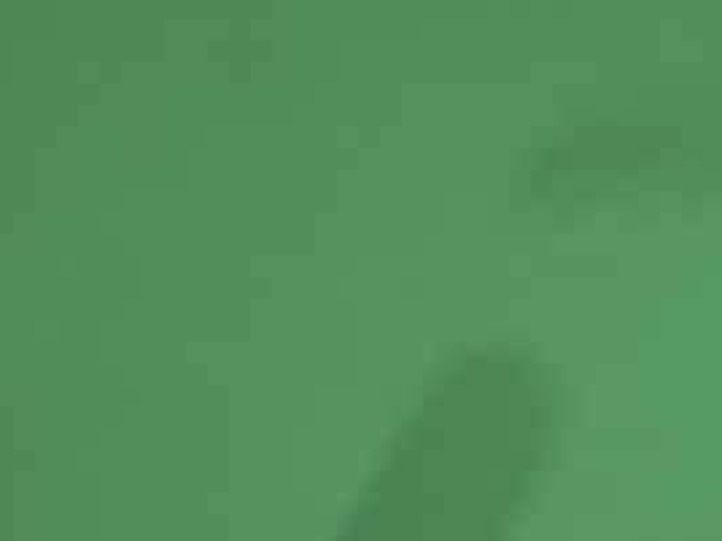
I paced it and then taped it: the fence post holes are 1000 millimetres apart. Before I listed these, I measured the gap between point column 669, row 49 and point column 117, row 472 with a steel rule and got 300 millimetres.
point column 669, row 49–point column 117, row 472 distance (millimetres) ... 300
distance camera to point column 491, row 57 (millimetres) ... 440
